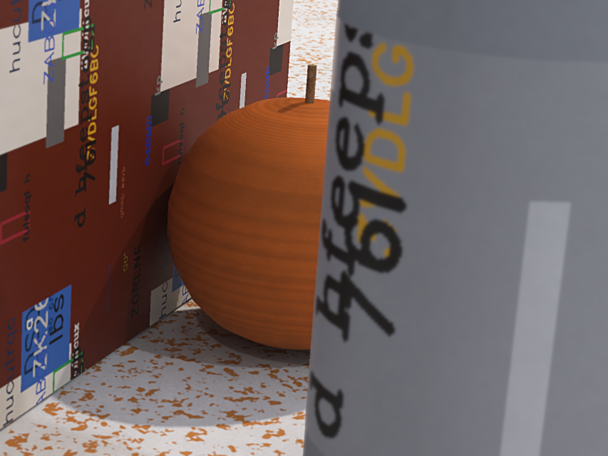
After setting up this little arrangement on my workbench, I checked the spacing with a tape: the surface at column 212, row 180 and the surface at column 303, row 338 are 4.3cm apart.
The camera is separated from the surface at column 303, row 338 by 37.4cm.
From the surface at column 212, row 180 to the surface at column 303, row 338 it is 4.3cm.
